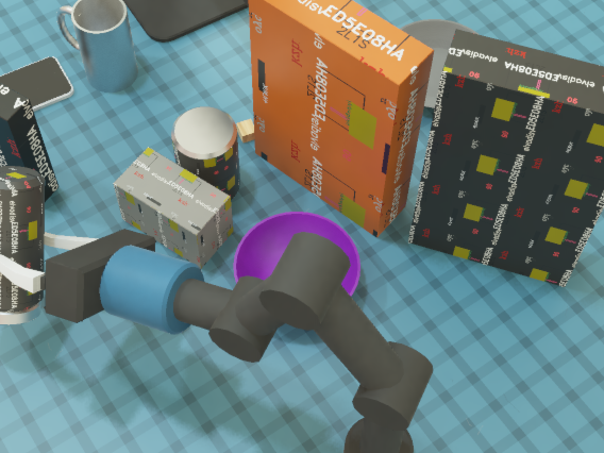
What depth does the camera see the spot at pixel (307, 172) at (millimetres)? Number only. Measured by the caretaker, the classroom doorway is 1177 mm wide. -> 1226
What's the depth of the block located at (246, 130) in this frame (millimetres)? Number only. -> 1284
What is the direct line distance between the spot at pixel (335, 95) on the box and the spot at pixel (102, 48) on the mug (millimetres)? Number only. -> 345
